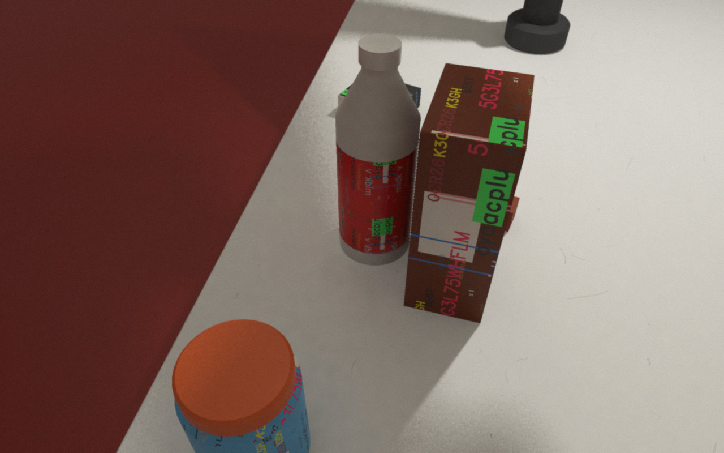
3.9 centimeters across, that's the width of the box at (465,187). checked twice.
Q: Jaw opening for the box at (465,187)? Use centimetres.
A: 3.9 cm
